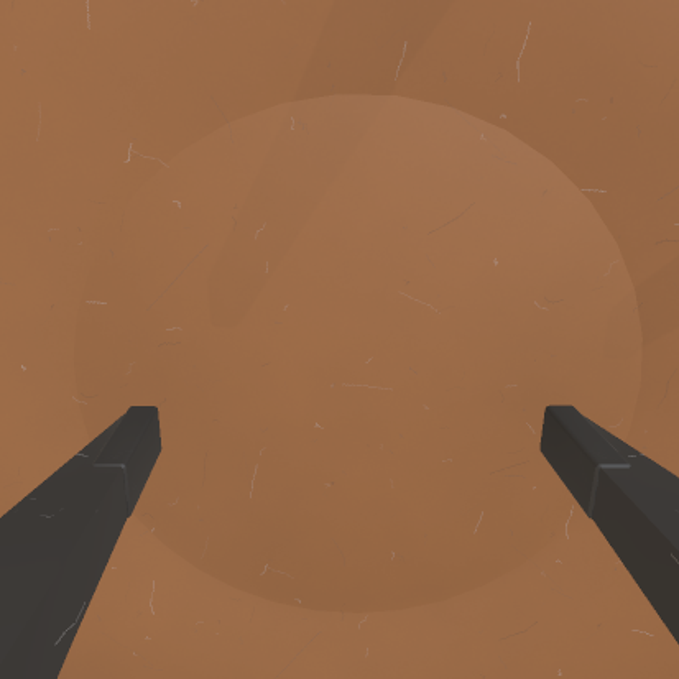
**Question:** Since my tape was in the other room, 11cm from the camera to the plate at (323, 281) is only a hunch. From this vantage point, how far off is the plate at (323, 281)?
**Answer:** around 14.8cm

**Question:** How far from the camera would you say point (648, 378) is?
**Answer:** around 15.8cm

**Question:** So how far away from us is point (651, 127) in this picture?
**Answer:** around 13.1cm

